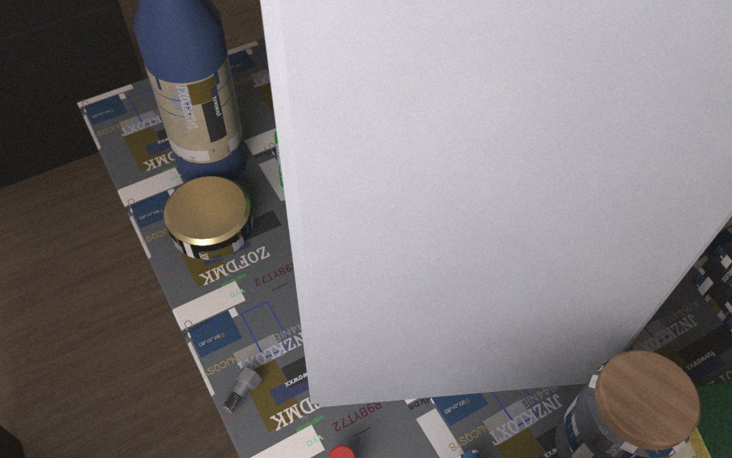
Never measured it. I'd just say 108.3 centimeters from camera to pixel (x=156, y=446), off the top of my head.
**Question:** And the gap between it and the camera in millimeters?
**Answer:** Around 1319 mm.

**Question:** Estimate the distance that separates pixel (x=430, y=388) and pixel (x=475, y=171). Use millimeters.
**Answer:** Around 293 mm.

